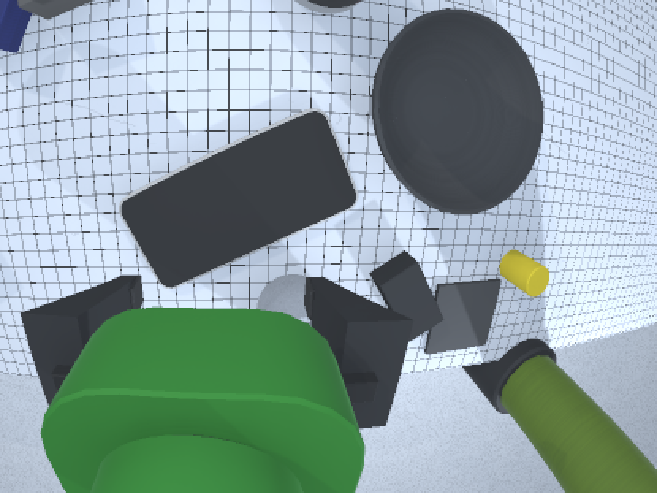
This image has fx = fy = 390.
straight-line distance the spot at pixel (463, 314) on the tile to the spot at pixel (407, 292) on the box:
83 millimetres
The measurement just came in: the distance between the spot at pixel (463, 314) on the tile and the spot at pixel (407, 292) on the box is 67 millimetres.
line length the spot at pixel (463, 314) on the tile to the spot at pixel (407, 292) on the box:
67 millimetres
